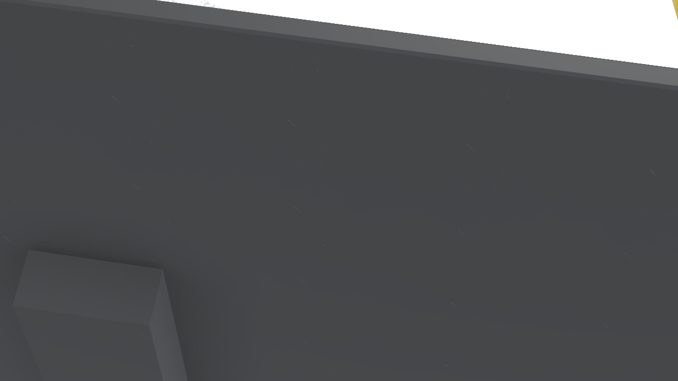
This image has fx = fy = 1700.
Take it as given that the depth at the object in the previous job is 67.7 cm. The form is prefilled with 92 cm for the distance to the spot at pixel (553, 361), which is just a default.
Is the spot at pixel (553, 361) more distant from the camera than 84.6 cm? no
